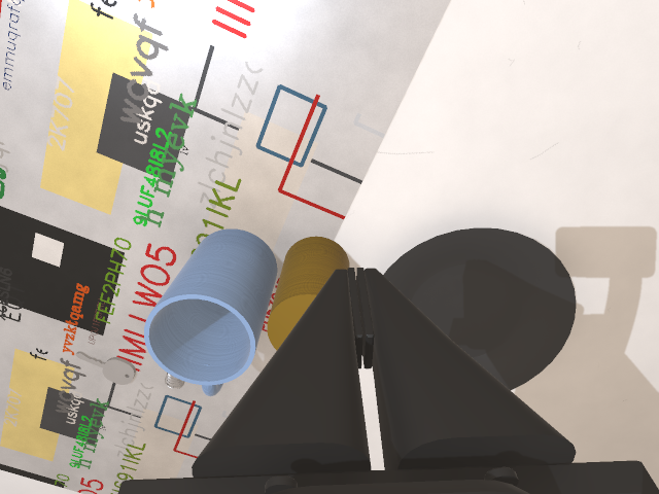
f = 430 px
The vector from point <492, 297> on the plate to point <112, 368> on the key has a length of 33.3 centimetres.
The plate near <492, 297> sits 34.6 centimetres from the camera.
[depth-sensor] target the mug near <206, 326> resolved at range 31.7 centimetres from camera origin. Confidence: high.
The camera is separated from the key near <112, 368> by 38.8 centimetres.
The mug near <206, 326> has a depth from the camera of 31.7 centimetres.
